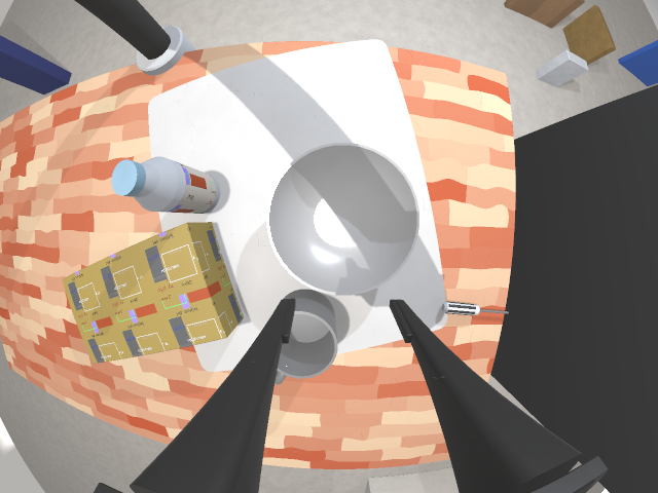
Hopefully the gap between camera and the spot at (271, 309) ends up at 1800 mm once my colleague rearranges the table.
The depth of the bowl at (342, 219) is 348 mm.
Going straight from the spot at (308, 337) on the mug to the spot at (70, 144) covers 536 mm.
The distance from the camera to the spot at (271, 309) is 361 mm.
